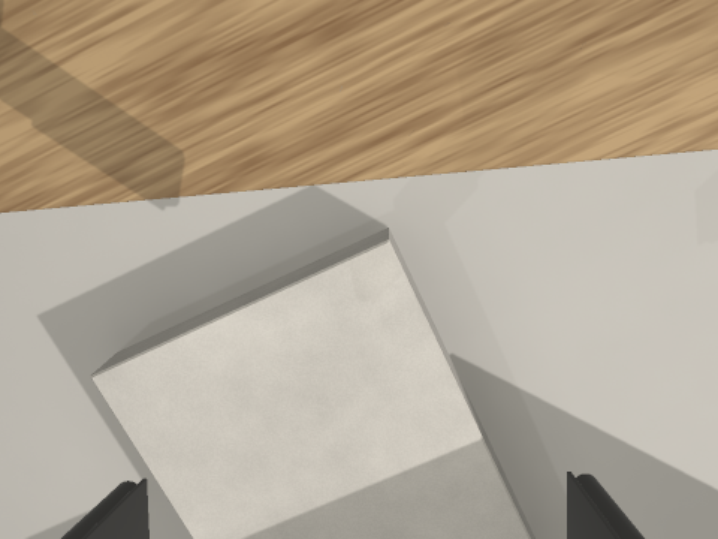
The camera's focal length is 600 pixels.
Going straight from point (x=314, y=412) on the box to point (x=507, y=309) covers 84 millimetres.
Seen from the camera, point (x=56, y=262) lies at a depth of 239 millimetres.
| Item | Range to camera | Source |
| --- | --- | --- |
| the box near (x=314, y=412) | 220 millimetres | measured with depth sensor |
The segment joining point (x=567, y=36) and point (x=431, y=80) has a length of 50 millimetres.
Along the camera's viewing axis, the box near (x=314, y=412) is 220 millimetres out.
